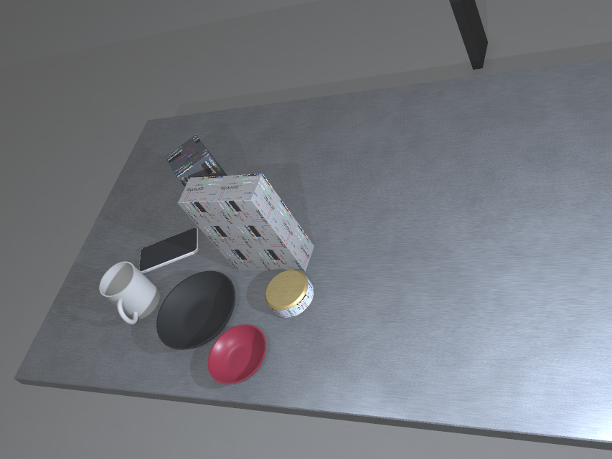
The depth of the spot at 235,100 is 2.928 m.
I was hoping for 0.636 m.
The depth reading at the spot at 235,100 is 2.928 m.
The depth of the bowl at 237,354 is 1.29 m.
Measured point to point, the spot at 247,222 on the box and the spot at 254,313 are 0.184 m apart.
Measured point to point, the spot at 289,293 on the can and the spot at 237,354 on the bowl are 0.143 m apart.
